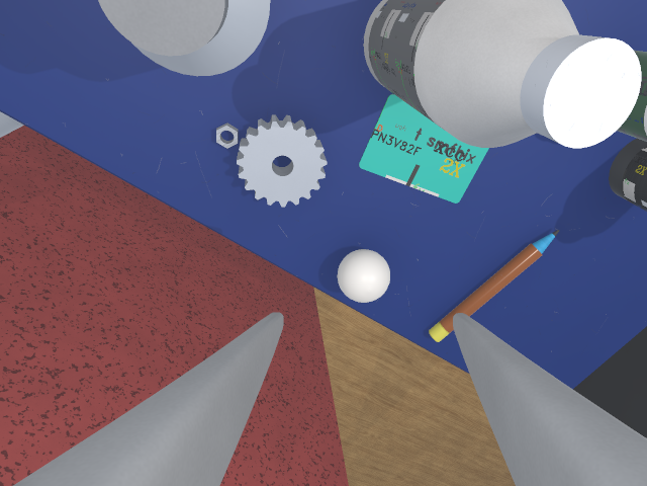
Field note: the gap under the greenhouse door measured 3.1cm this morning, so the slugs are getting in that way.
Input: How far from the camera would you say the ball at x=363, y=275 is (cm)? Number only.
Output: 30.8
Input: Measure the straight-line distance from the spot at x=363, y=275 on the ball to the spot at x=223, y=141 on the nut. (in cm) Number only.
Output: 12.8
